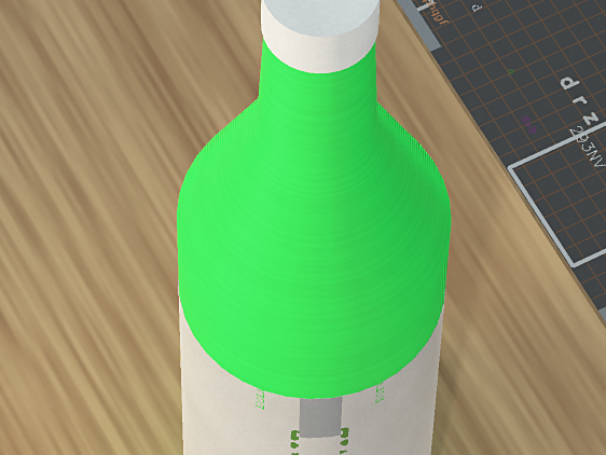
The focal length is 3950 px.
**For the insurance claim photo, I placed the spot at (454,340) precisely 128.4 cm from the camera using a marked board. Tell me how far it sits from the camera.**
128.4 cm.

